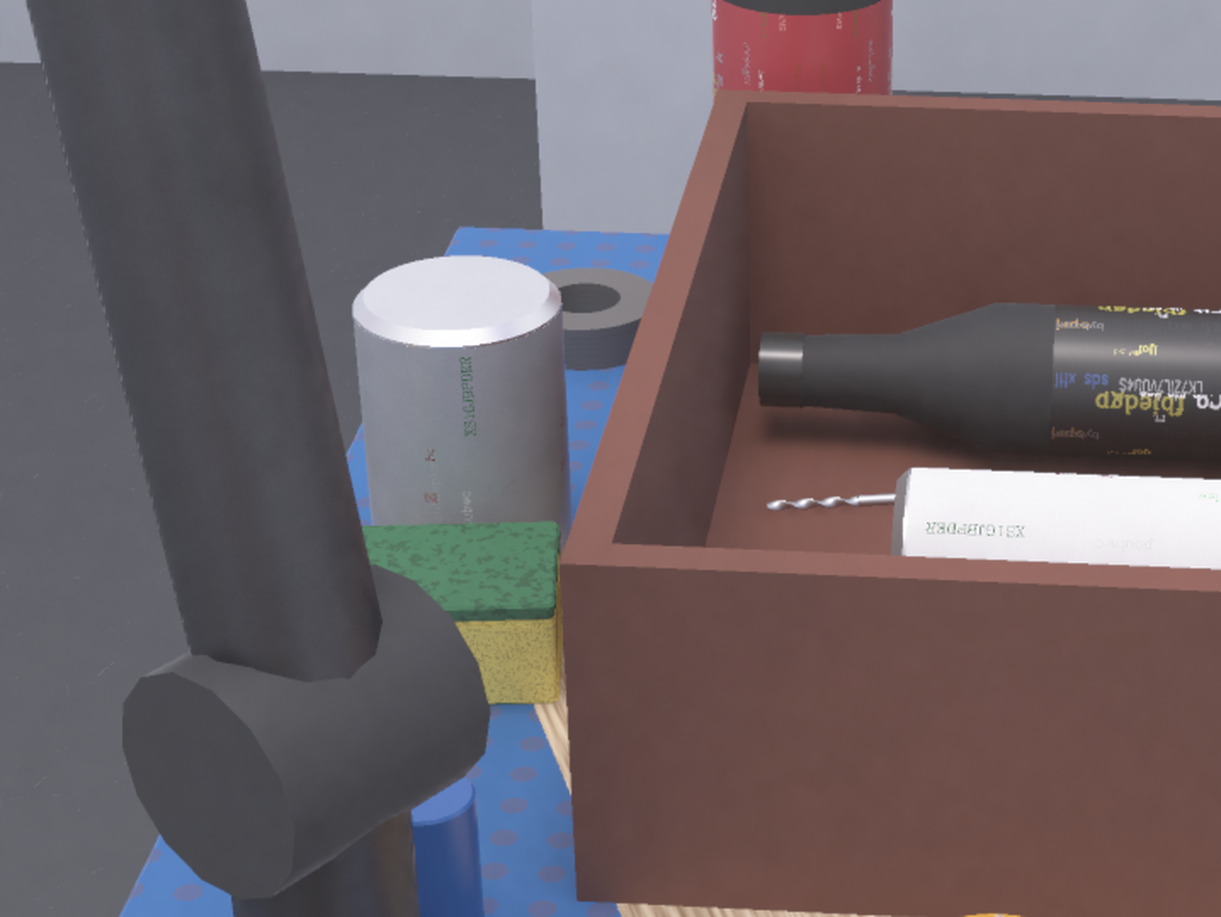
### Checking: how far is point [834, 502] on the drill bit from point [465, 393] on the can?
170 millimeters

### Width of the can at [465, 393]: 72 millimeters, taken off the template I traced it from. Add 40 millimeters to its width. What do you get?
112 millimeters

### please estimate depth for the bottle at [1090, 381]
1106 millimeters

